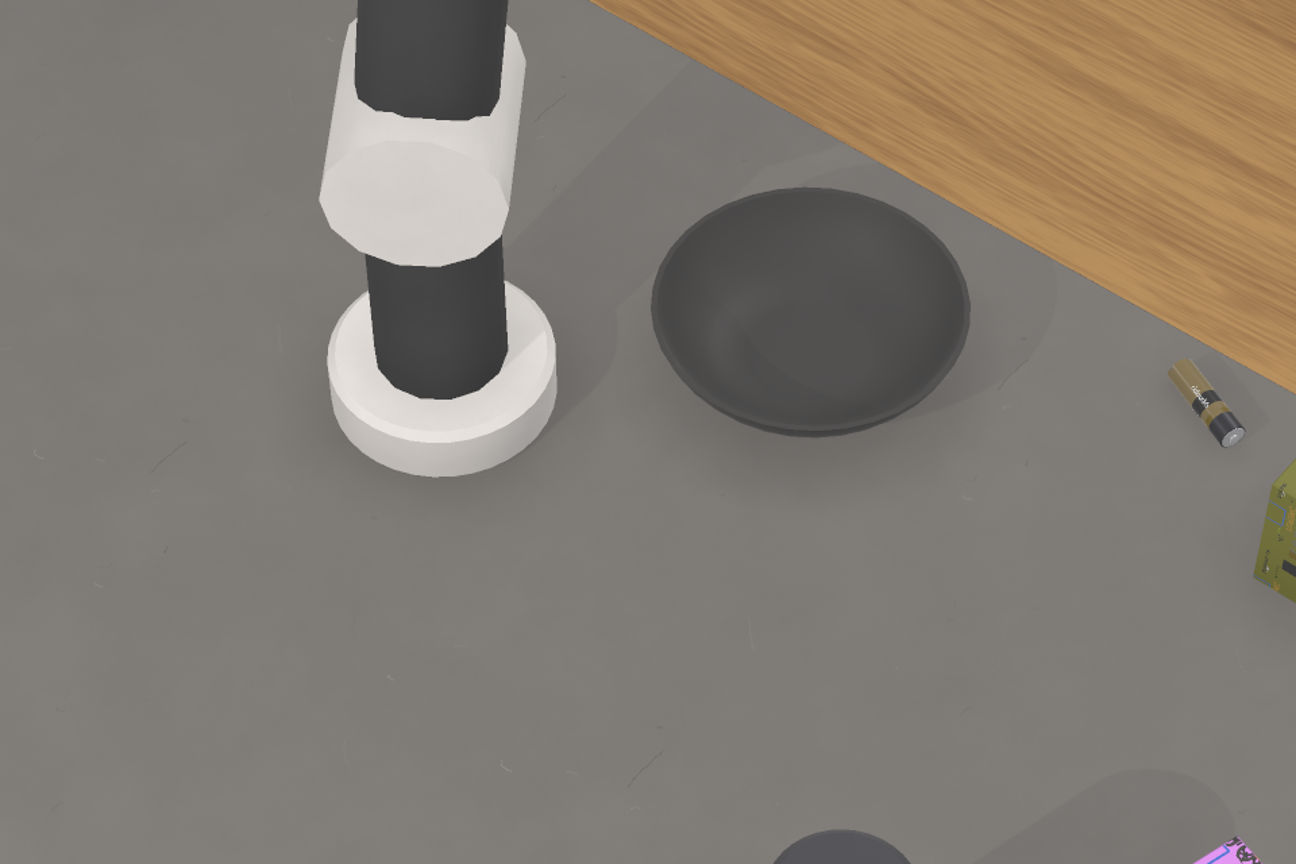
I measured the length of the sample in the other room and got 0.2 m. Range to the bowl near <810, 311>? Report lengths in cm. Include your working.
Real span ≈ 15.9 cm
Edge pixels: (651, 312), (969, 312)
Span in the image = 969 - 651 = 318 px
Focal length ≈ 3700 px
Depth = focal length × real span / span in the image = 3700 × 15.9 / 318 = 185.0 cm
